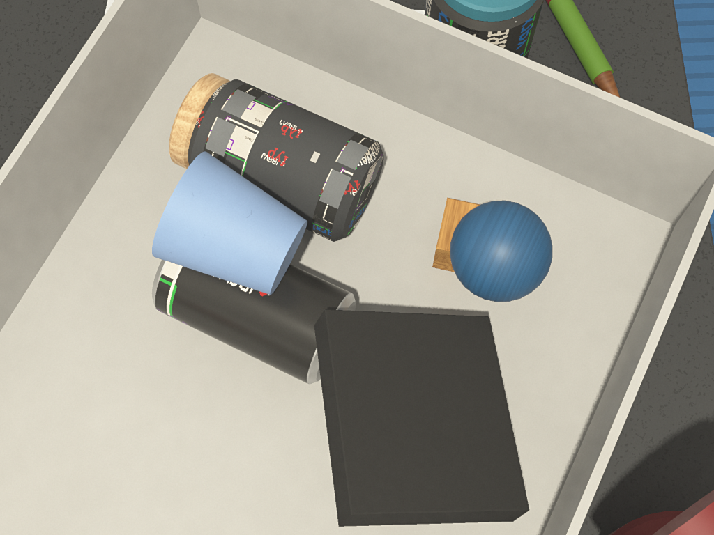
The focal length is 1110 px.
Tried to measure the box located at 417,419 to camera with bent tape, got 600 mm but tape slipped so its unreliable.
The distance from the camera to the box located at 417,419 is 658 mm.
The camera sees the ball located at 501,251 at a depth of 678 mm.
